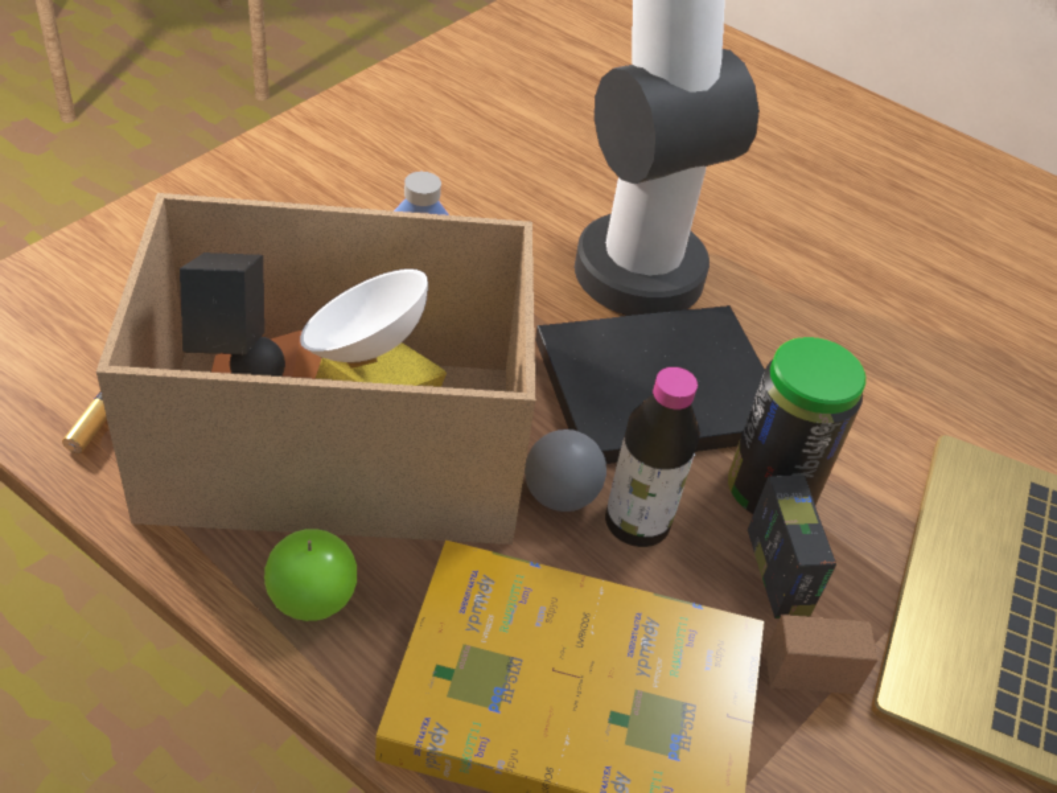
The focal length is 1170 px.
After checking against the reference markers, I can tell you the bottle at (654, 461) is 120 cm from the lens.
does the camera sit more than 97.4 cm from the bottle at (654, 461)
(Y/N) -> Y
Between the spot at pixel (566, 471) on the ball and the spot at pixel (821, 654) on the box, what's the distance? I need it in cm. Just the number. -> 32.2
